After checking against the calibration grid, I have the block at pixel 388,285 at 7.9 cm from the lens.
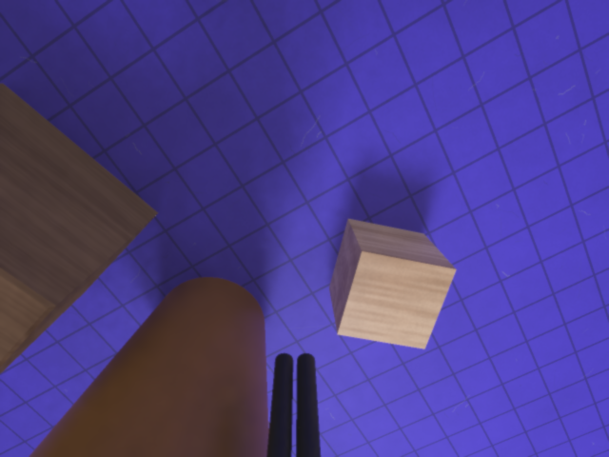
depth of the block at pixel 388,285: 7.9 cm
